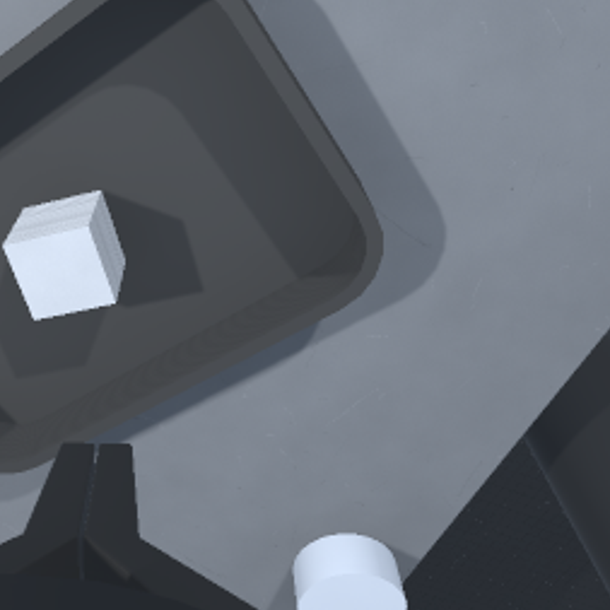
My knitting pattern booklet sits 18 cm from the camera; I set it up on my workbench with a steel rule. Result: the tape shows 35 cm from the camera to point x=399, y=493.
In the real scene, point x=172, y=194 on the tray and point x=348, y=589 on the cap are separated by 20 cm, point to point.
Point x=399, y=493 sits 35 cm from the camera.
